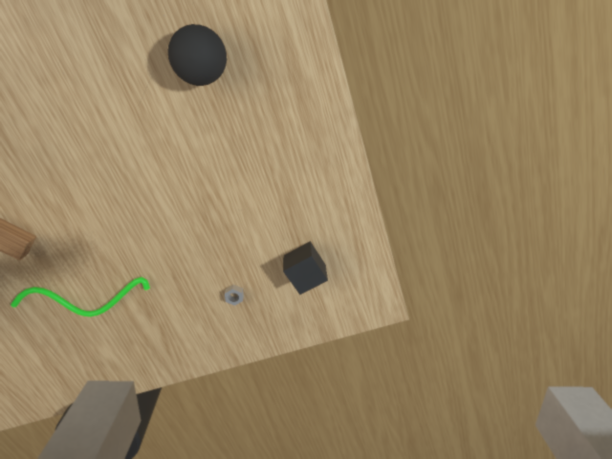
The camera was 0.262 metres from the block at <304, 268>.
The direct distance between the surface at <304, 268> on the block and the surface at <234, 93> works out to 0.113 metres.
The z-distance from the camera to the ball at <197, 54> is 0.2 metres.
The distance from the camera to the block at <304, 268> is 0.262 metres.
